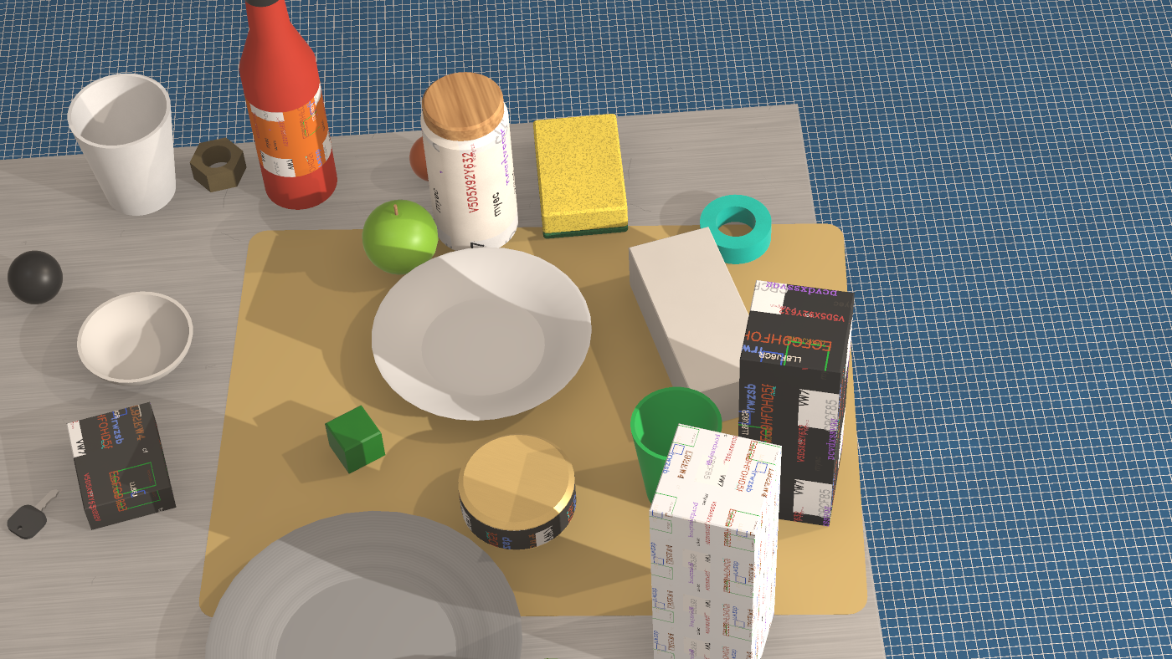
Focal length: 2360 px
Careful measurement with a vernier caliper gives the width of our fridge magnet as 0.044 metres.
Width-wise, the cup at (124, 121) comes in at 0.07 metres.
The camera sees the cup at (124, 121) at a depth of 1.93 metres.
